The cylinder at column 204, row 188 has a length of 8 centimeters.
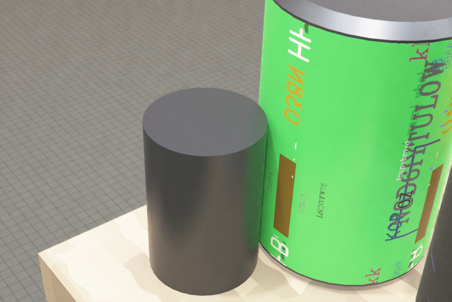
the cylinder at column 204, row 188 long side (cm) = 8
